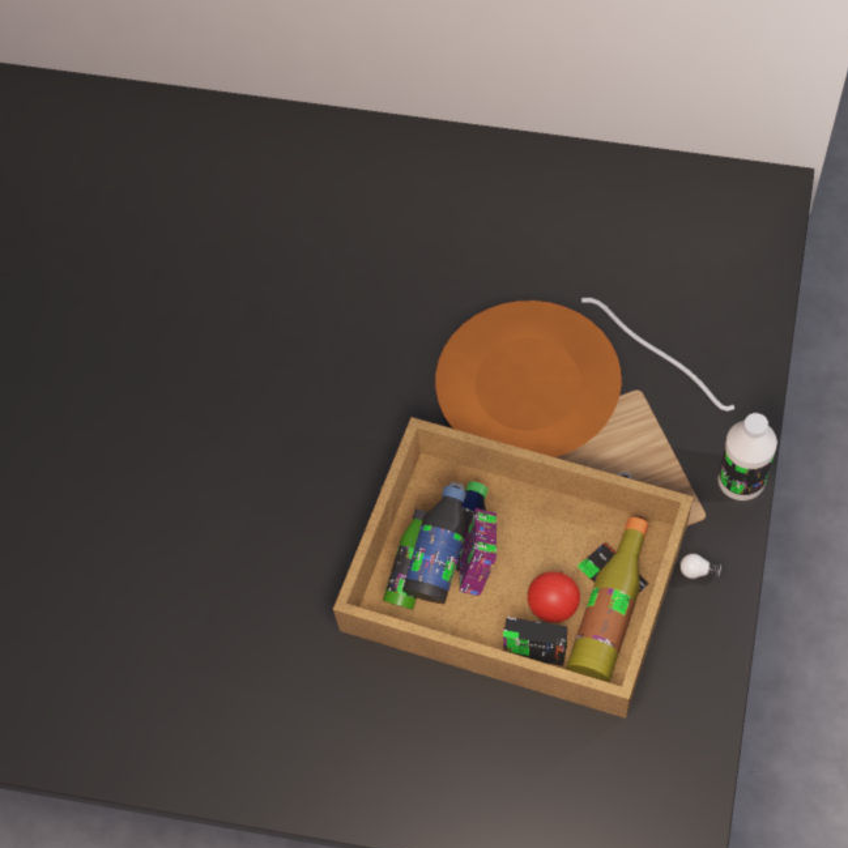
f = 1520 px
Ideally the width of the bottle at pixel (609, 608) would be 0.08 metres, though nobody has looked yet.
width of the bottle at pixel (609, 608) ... 0.06 metres.
